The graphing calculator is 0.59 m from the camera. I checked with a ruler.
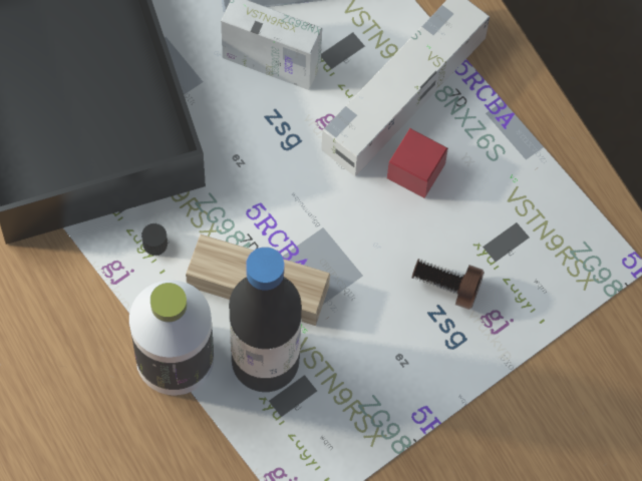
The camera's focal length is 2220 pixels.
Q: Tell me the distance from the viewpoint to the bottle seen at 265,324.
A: 1.8 m.
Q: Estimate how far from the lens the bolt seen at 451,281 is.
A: 1.96 m.
